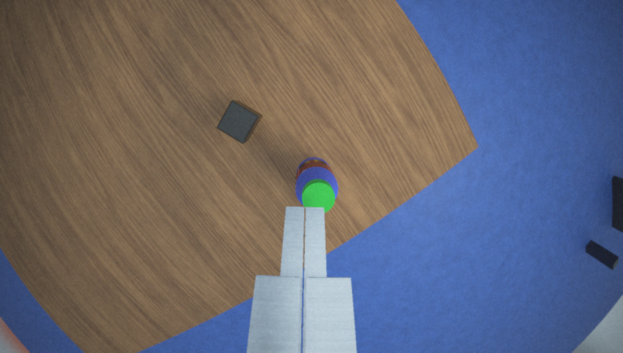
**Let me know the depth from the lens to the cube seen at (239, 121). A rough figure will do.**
11 inches

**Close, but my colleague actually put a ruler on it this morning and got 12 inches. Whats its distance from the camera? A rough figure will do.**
12 inches

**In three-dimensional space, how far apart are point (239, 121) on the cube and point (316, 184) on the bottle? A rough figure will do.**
5 inches

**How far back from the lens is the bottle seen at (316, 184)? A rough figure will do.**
10 inches

